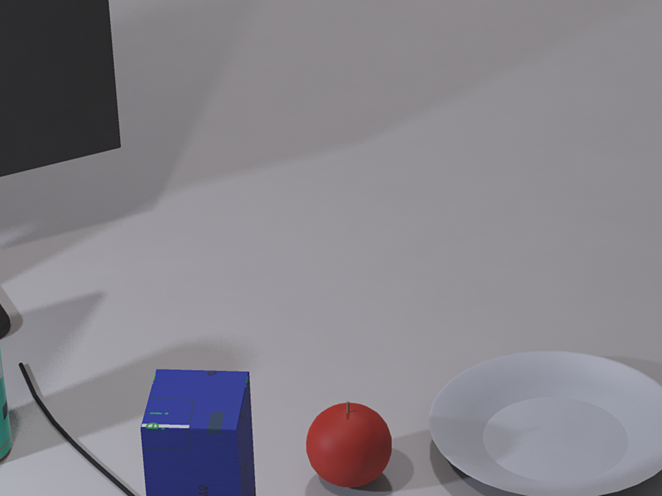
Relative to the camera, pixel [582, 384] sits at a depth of 192 cm.
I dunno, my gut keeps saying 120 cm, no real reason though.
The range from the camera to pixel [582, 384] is 192 cm.
